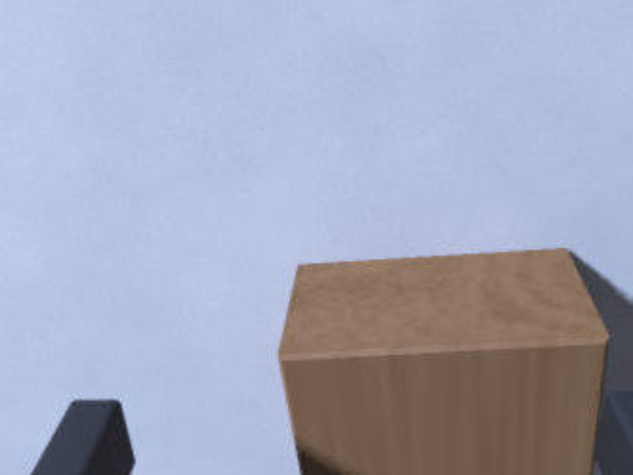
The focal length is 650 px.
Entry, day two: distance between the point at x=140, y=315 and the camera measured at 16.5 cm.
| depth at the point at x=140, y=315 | 16.5 cm. |
